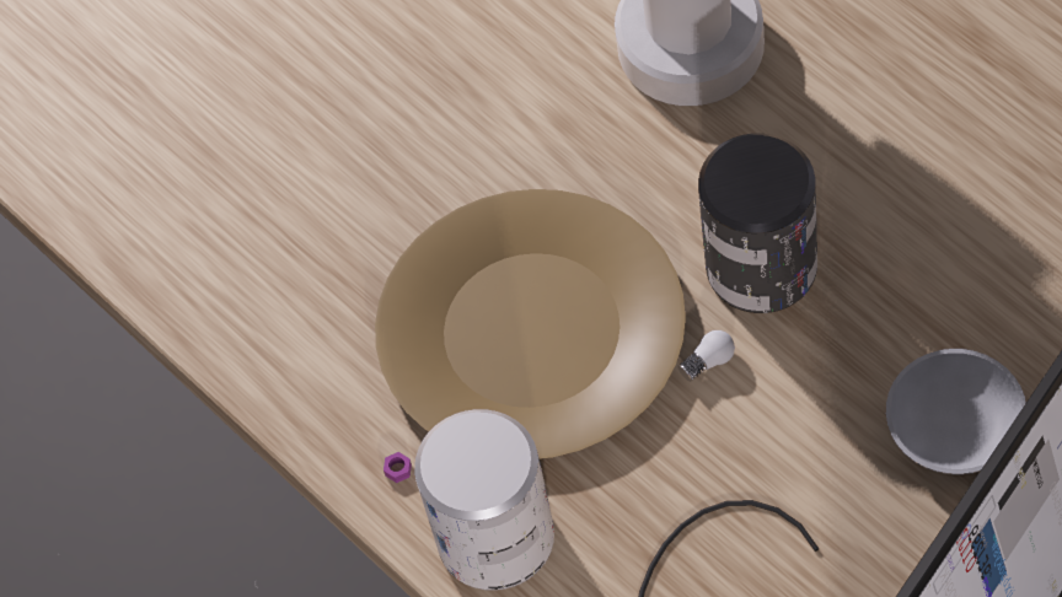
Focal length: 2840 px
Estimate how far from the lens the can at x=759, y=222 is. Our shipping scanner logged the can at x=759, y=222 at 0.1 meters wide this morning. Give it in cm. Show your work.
Actual size ≈ 10.0 cm (as stated)
Endpoints: (701, 224), (815, 221)
Apparent size = √((815 − 701)² + (224 − 221)²) = 114 px
Distance from the camera = focal length × actual size ÷ apparent size = 2840 × 10.0 ÷ 114 = 249.1 cm
